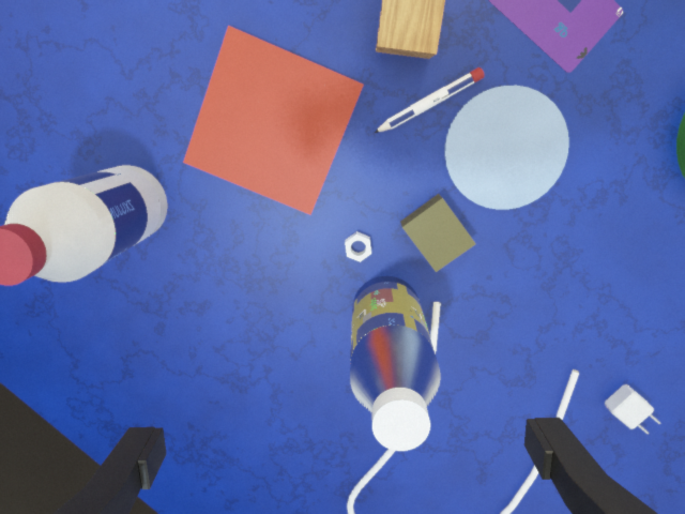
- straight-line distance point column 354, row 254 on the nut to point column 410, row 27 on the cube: 16.8 cm
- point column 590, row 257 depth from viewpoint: 43.1 cm
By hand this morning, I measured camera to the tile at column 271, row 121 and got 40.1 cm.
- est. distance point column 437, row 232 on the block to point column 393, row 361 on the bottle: 12.9 cm
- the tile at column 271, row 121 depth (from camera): 40.1 cm
